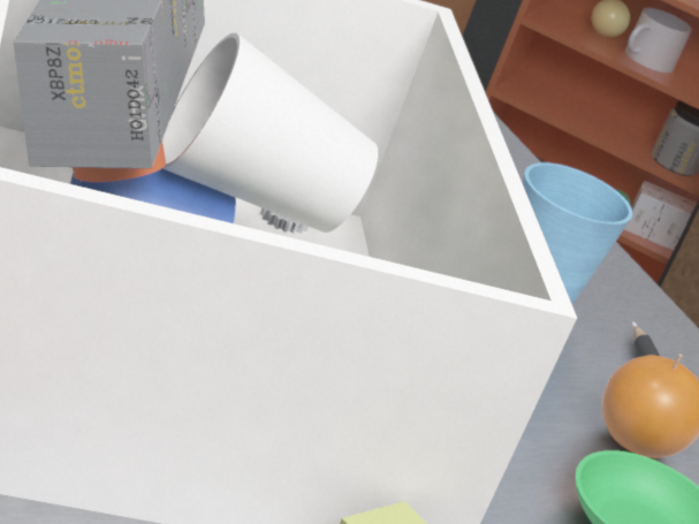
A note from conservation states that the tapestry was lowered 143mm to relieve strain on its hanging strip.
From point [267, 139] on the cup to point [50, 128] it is 134mm.
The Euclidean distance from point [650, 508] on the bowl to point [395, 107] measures 347mm.
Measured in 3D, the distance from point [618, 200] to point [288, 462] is 446mm.
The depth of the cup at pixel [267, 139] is 925mm.
